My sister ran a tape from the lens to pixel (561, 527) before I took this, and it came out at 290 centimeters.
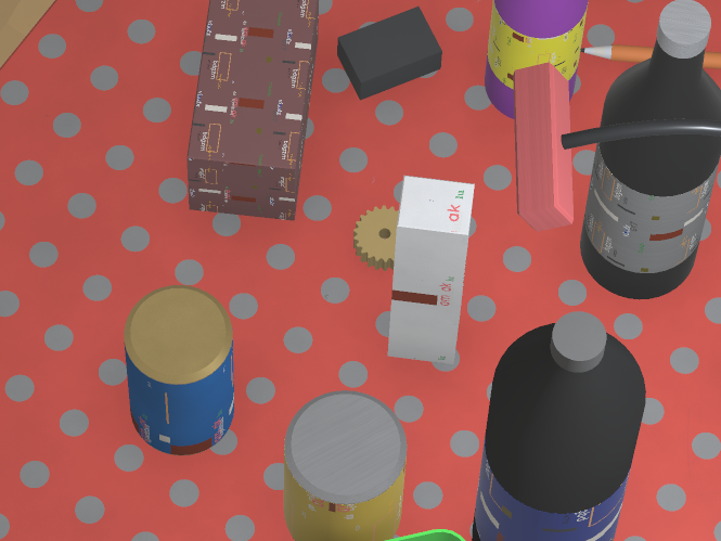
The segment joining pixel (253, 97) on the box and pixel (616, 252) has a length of 34 centimeters.
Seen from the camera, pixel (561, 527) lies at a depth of 290 centimeters.
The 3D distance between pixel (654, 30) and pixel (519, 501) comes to 59 centimeters.
